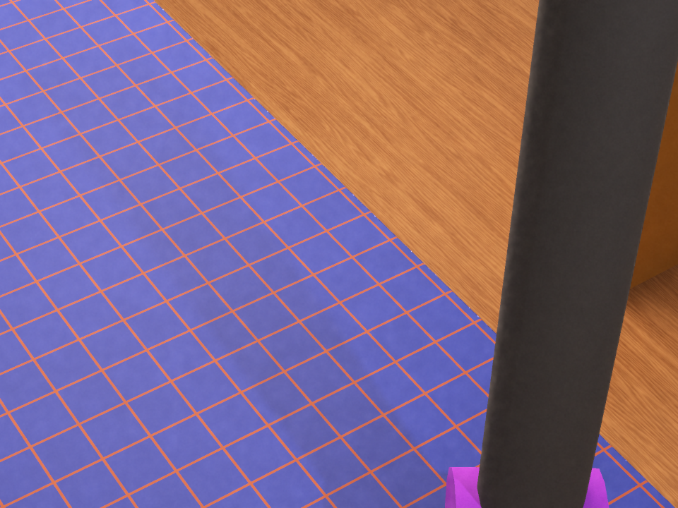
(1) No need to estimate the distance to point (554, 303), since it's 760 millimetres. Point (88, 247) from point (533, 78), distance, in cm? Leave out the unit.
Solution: 73.7
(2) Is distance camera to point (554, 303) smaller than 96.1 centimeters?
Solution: Yes.
